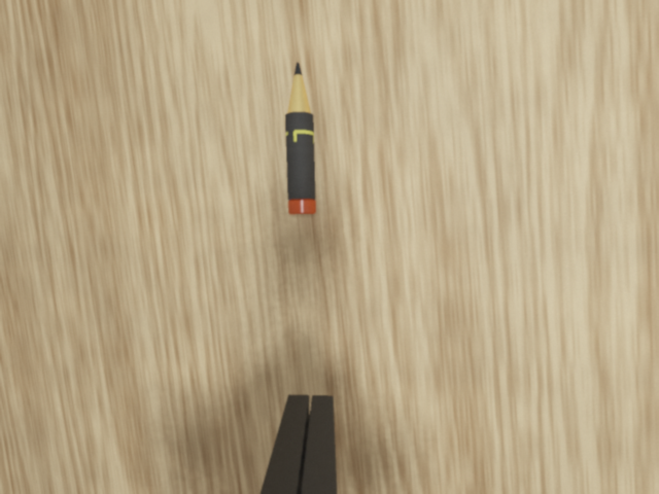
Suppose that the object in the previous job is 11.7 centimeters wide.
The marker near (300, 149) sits 21.8 centimeters from the camera.
